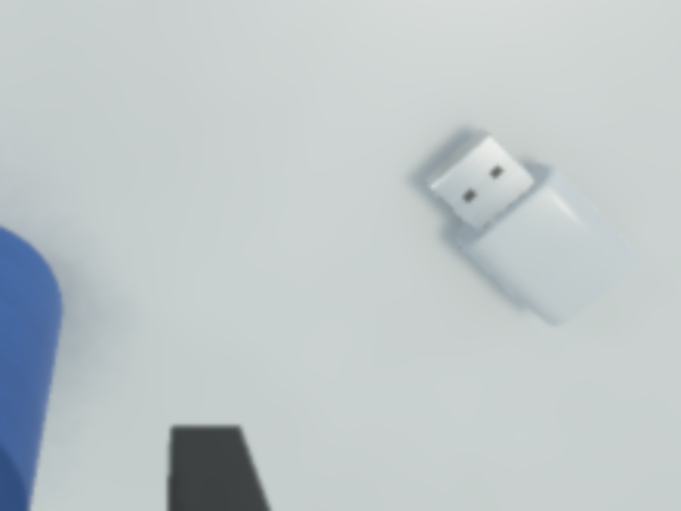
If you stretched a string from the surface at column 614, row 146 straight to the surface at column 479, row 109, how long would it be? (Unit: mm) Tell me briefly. Around 24 millimetres.
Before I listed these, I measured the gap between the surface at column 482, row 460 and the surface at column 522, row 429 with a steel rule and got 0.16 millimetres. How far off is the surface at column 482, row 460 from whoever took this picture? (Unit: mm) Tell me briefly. The camera is 183 millimetres from the surface at column 482, row 460.
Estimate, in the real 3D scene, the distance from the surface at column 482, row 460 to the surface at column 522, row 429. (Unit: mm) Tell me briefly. About 10 millimetres, going by the photo. Is 0.16 millimetres a typo?
